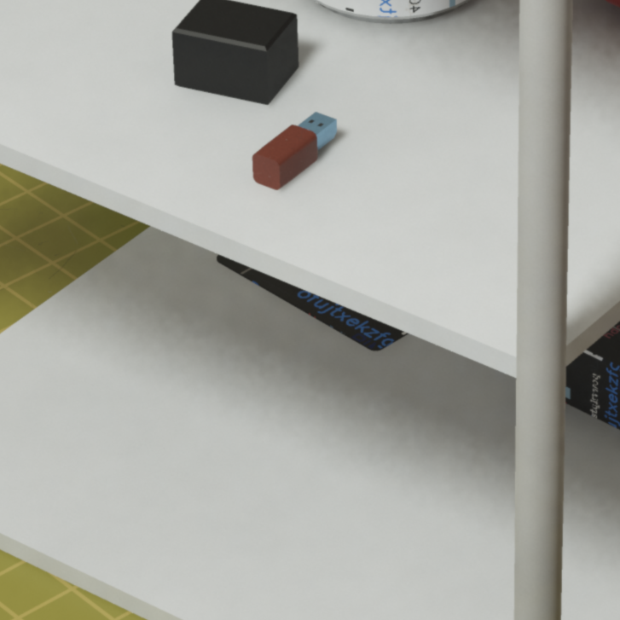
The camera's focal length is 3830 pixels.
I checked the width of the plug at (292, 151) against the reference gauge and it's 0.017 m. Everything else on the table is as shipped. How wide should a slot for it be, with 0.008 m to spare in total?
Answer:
That would be 0.025 m.
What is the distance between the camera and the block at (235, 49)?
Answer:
The depth is 1.565 m.
